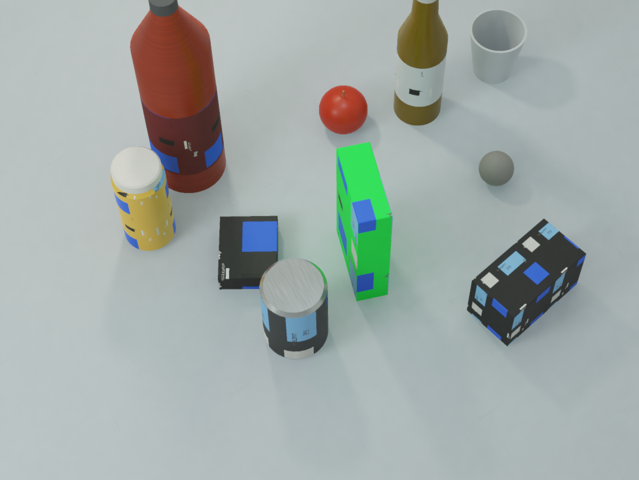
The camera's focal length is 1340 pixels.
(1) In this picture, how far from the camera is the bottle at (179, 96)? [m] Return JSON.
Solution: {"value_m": 1.47}
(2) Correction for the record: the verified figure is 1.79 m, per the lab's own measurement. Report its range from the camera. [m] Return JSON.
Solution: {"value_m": 1.79}
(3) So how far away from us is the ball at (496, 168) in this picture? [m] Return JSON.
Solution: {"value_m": 1.95}
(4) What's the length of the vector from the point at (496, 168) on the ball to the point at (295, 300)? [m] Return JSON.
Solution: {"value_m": 0.4}
